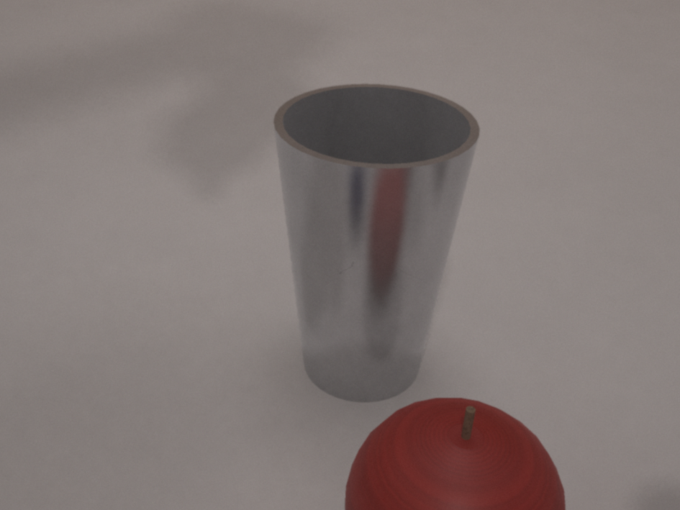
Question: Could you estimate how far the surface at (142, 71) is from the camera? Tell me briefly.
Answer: The range from the camera to the surface at (142, 71) is 22.8 inches.

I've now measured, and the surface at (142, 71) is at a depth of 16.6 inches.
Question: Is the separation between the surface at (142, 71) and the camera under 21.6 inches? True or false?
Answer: true

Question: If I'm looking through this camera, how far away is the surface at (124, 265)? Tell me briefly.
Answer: The depth of the surface at (124, 265) is 10.3 inches.

